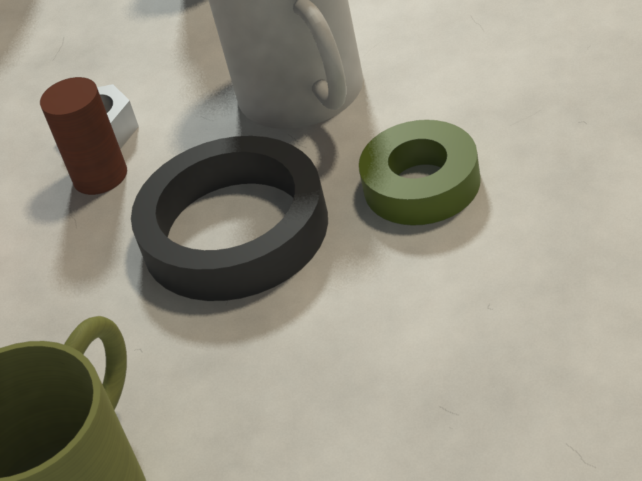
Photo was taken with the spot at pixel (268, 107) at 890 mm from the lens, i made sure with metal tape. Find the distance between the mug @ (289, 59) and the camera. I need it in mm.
Approximately 858 mm
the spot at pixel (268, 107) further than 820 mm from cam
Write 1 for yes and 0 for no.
1
